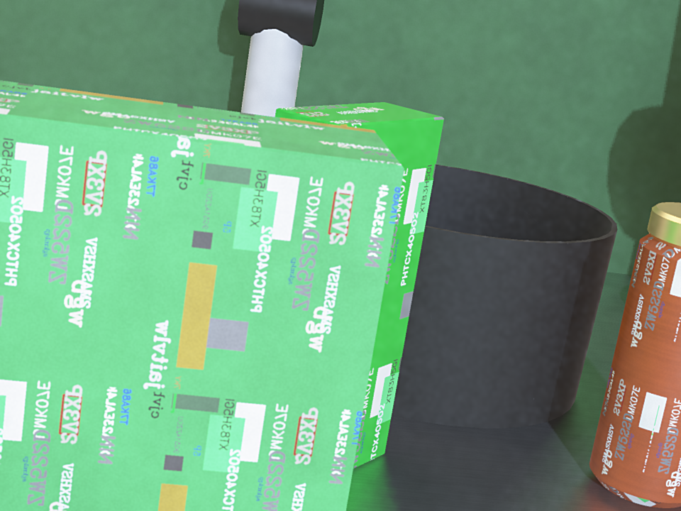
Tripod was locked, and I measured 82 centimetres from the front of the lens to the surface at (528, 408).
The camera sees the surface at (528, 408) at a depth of 82 centimetres.
